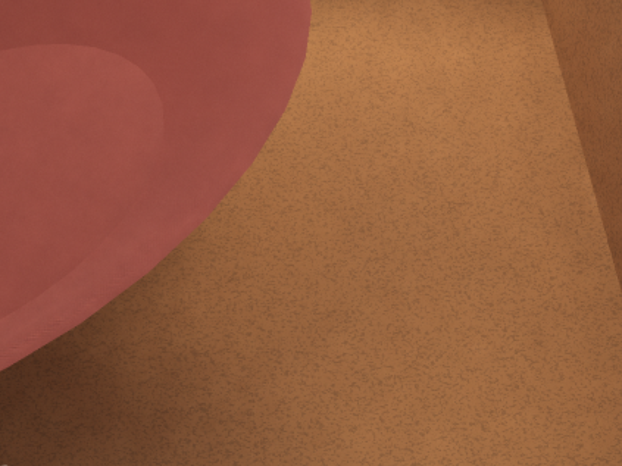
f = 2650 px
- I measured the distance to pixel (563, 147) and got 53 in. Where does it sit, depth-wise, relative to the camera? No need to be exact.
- 53 in.
